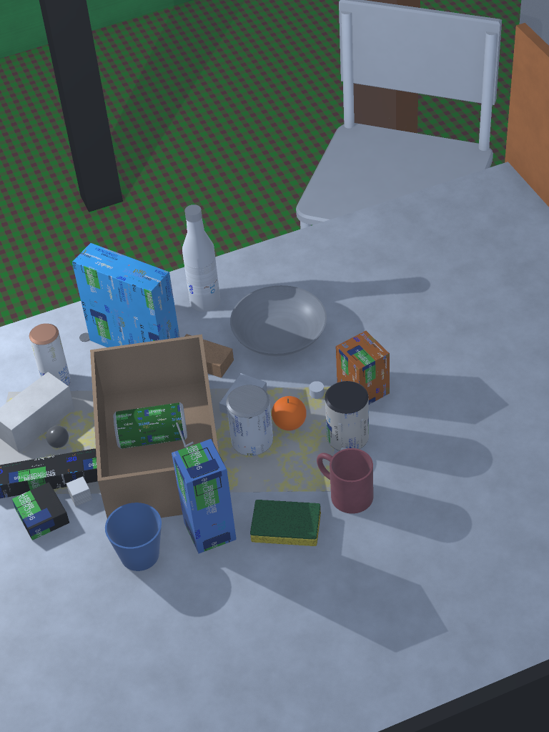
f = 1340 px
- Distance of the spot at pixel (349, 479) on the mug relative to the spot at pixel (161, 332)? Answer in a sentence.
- The vector from the spot at pixel (349, 479) on the mug to the spot at pixel (161, 332) has a length of 0.44 m.
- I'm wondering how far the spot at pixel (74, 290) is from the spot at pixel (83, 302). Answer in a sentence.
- Between the spot at pixel (83, 302) and the spot at pixel (74, 290), the distance is 1.54 m.
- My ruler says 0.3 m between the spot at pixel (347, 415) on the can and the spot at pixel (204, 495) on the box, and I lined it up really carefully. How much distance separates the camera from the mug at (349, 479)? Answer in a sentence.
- The scene depth at the mug at (349, 479) is 2.27 m.
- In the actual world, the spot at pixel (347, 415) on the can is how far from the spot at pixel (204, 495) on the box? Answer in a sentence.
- Taking depth into account, the spot at pixel (347, 415) on the can and the spot at pixel (204, 495) on the box are 0.3 m apart.
